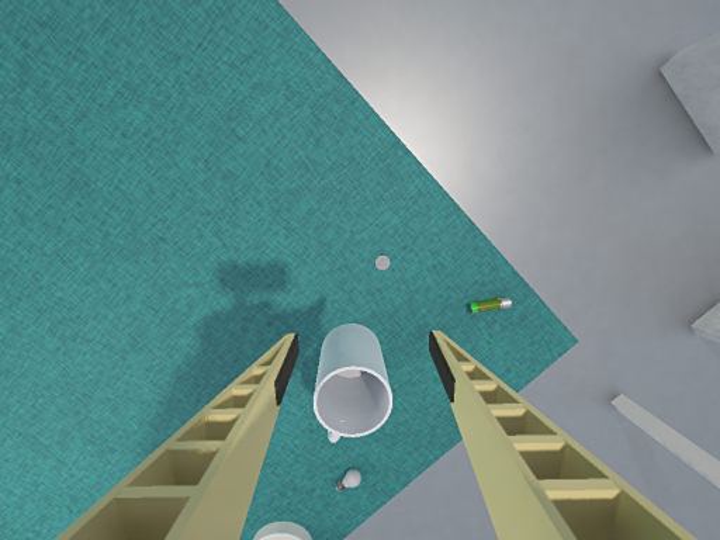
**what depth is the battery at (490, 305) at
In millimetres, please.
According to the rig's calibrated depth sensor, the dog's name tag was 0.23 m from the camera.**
385 mm.

